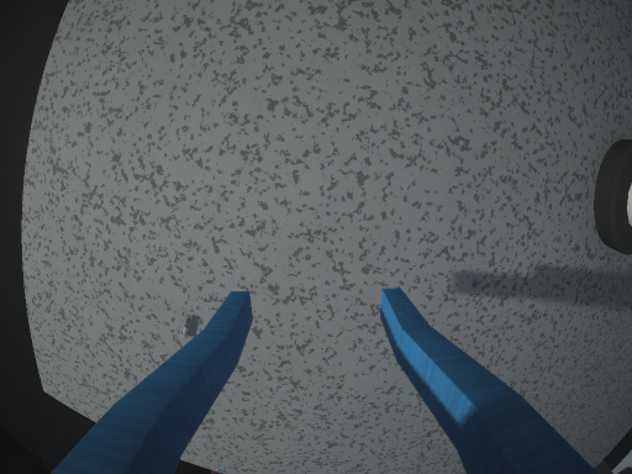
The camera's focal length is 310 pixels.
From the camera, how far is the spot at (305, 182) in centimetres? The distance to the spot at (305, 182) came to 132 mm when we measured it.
13.2 cm
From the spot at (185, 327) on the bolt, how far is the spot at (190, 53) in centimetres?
approx. 13.4 cm
